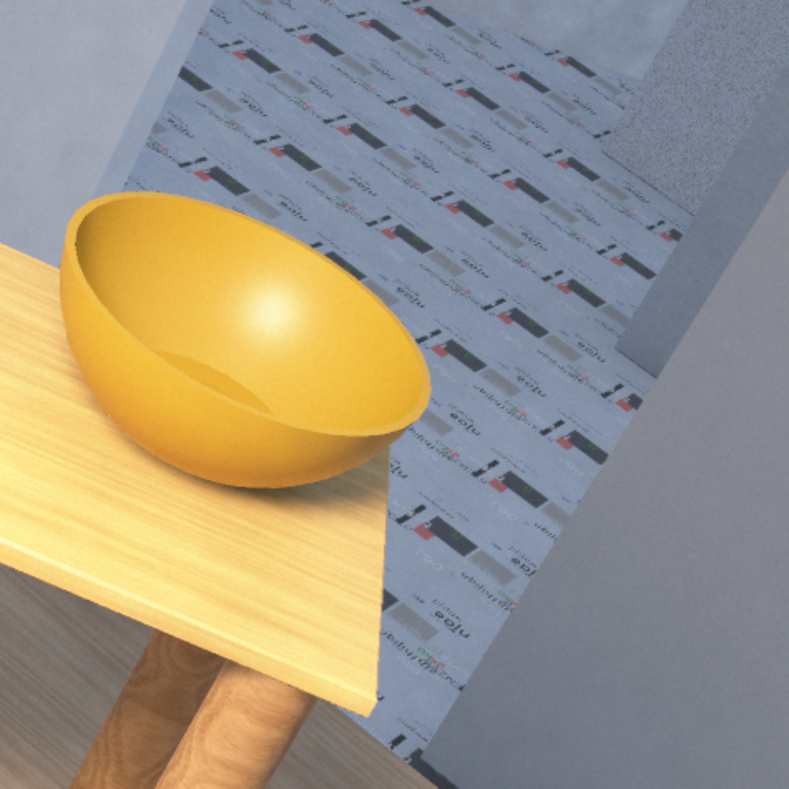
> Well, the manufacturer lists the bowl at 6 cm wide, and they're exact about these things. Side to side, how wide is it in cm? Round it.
6 cm.
